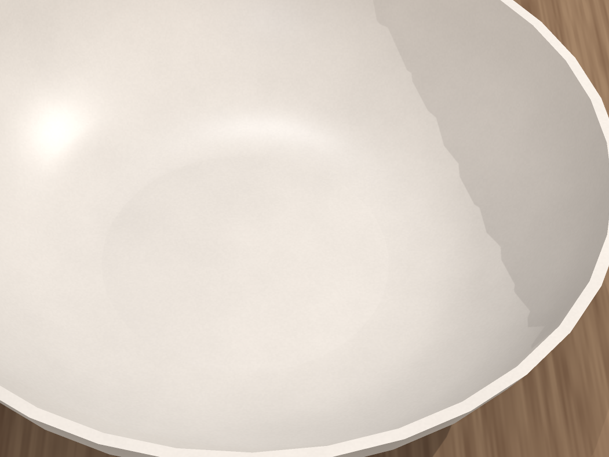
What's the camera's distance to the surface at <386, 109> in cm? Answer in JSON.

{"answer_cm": 44.2}

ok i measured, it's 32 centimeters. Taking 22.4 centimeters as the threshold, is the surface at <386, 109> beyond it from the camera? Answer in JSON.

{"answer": true}

